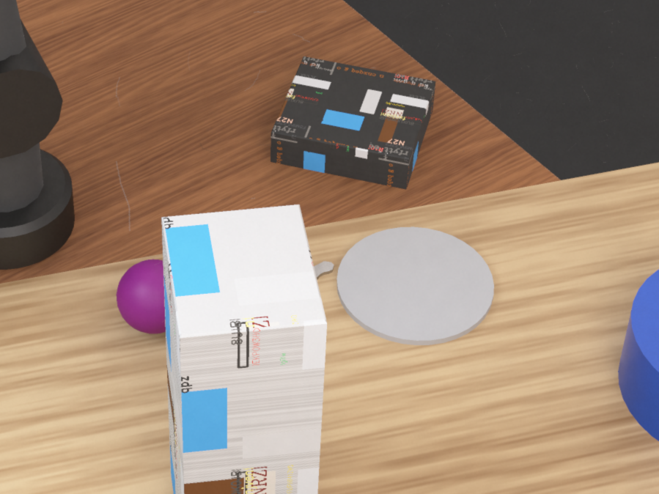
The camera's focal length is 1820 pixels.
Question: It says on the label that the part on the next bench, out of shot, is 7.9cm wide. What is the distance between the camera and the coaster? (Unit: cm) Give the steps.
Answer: Physical size ≈ 9.2 cm
Edges: (337, 286), (493, 286)
Apparent size = 493 - 337 = 156 px
Distance = focal length × physical size / apparent size = 1820 × 9.2 / 156 = 107.3 cm
